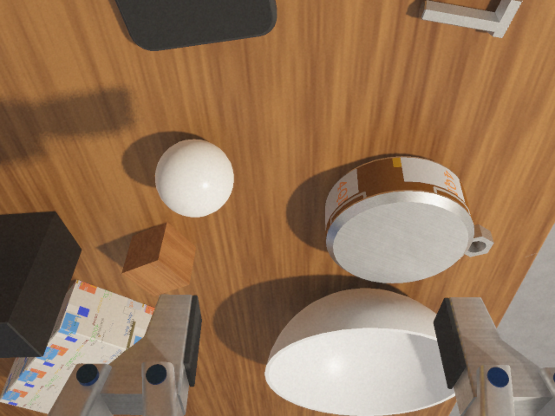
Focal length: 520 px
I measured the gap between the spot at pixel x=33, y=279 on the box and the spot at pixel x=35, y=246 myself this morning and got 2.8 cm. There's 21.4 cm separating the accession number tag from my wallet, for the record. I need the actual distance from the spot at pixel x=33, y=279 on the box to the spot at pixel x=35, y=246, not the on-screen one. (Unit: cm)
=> 2.8 cm
